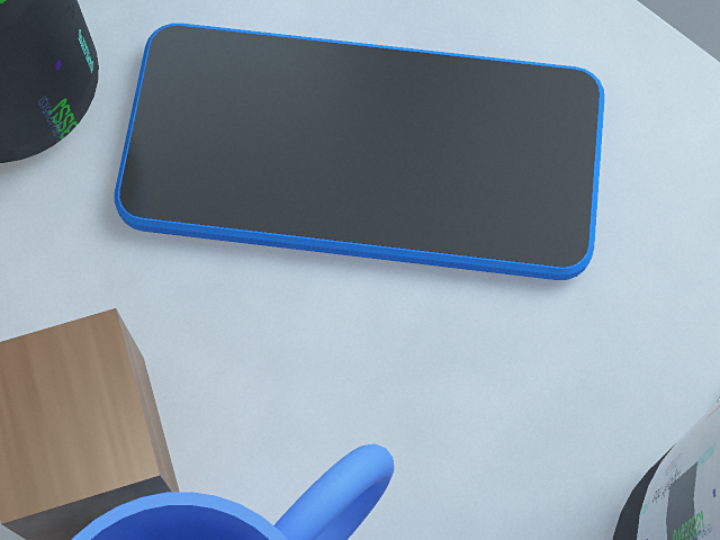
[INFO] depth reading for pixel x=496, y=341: 40.1 centimeters.
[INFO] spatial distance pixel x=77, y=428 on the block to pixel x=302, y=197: 10.8 centimeters.
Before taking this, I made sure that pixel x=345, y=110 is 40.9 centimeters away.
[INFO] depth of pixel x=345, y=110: 40.9 centimeters.
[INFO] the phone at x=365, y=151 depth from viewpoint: 40.4 centimeters.
